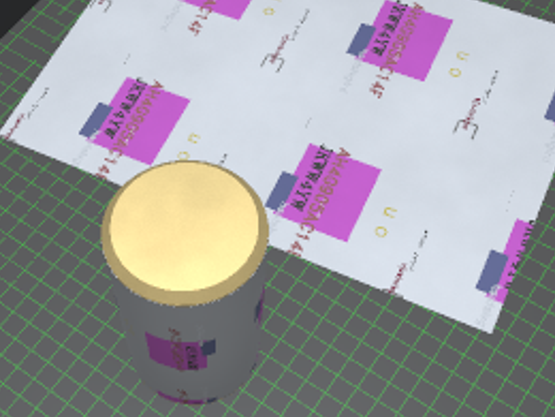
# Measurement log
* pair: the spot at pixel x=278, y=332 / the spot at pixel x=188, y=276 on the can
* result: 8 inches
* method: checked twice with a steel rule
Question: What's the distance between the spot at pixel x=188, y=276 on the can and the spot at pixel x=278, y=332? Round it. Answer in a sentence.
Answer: I get 8 inches.

